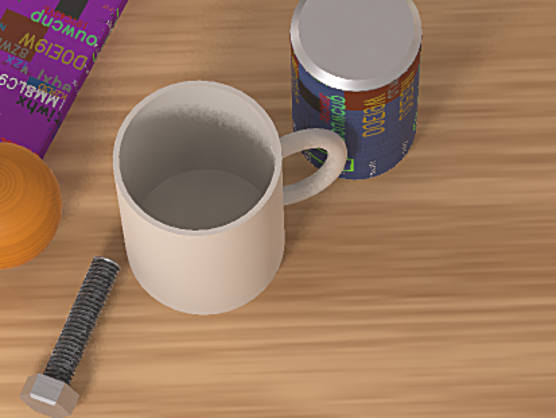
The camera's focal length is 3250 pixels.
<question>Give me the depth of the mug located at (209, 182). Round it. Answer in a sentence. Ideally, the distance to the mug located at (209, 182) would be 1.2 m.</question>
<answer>The mug located at (209, 182) sits 1.7 m from the camera.</answer>
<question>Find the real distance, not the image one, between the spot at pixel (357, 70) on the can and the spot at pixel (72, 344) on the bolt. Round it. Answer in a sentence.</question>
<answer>The spot at pixel (357, 70) on the can and the spot at pixel (72, 344) on the bolt are 0.2 m apart.</answer>
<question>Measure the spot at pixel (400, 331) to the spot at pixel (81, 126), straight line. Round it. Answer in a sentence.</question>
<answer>The spot at pixel (400, 331) and the spot at pixel (81, 126) are 0.2 m apart.</answer>
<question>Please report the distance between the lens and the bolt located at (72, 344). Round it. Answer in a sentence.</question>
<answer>Along the camera's viewing axis, the bolt located at (72, 344) is 1.7 m out.</answer>
